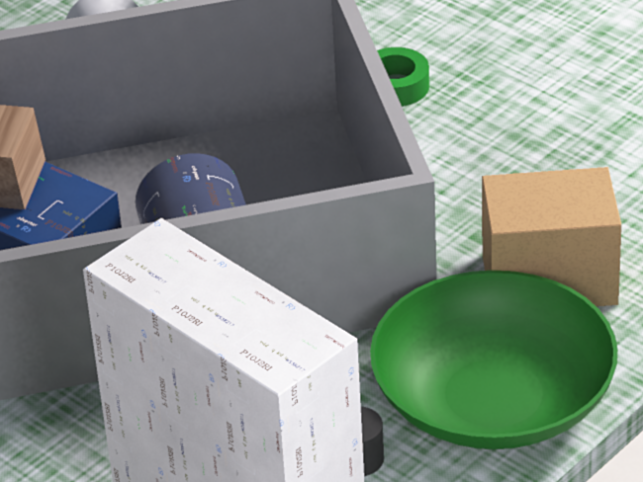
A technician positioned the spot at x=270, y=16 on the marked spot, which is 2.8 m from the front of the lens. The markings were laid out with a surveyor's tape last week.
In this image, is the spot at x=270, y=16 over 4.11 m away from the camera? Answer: No.
